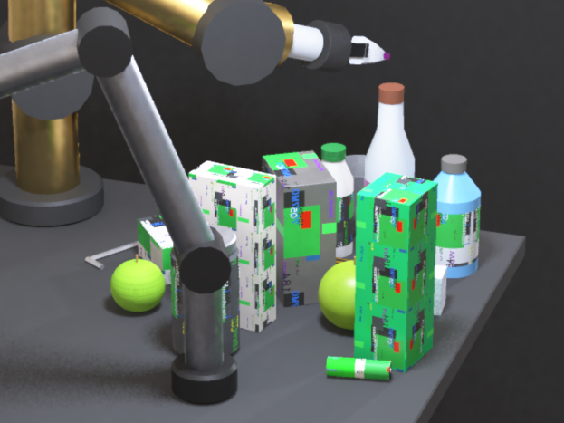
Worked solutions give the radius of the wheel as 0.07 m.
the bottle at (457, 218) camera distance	2.5 m
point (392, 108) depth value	2.47 m
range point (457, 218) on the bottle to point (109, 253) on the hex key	0.44 m
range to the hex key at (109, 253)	2.59 m
